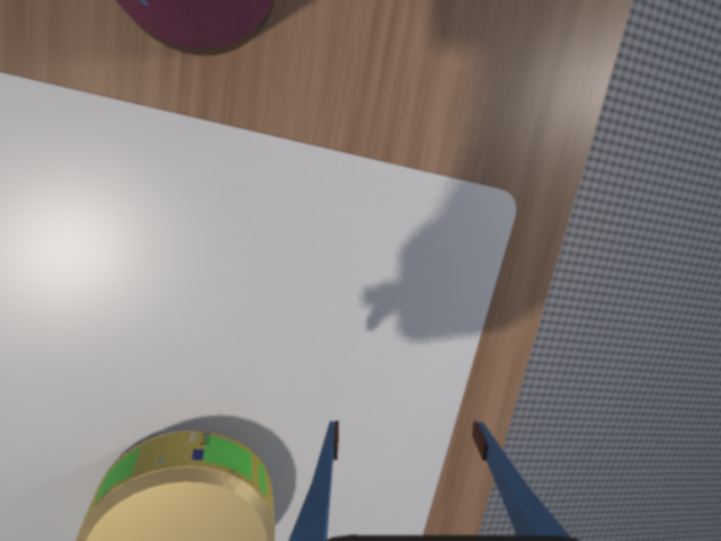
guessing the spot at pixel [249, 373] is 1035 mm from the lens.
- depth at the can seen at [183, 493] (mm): 192
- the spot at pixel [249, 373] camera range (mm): 223
